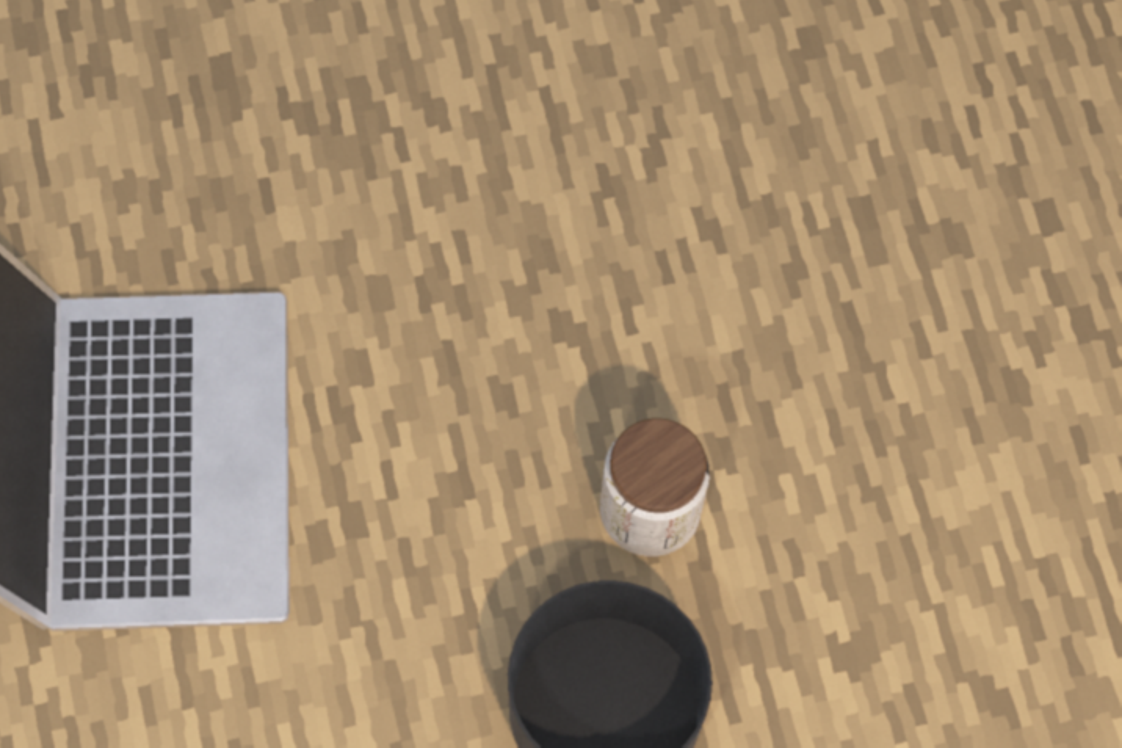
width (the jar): 9 centimetres
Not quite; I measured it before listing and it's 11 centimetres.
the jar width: 11 centimetres
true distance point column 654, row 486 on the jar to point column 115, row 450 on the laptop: 62 centimetres
